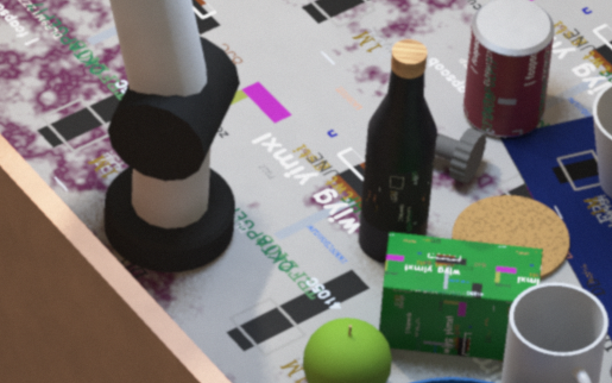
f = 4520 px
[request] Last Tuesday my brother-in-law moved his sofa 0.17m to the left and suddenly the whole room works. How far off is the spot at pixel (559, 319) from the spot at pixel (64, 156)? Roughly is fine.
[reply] 0.5m.
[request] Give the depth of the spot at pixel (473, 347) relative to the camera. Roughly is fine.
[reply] 3.9m.
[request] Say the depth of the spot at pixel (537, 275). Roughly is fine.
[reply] 3.9m.
